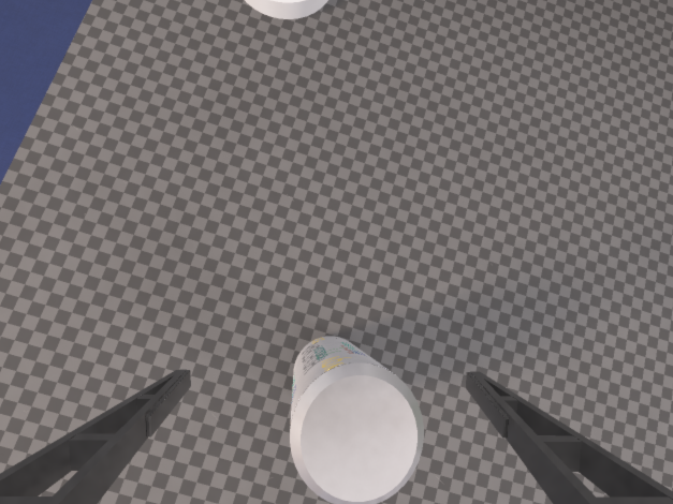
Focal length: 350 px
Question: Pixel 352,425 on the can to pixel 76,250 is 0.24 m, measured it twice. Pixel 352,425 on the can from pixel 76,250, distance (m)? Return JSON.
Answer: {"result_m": 0.24}

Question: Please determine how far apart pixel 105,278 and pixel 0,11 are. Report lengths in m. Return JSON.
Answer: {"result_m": 1.427}

